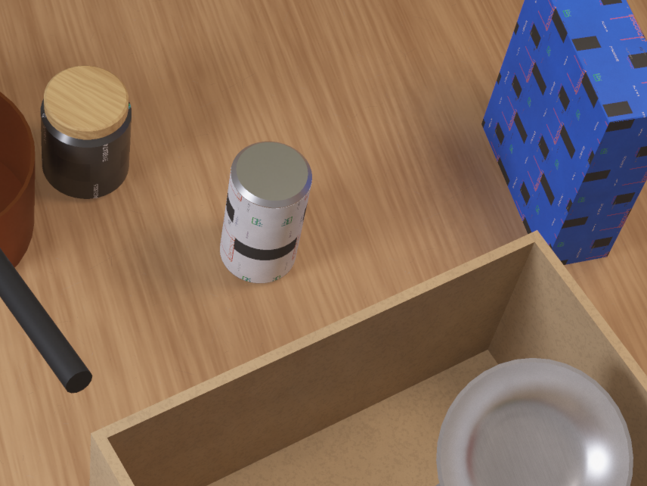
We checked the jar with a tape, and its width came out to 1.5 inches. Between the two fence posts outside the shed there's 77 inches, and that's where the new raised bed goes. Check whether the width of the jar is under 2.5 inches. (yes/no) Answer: Yes
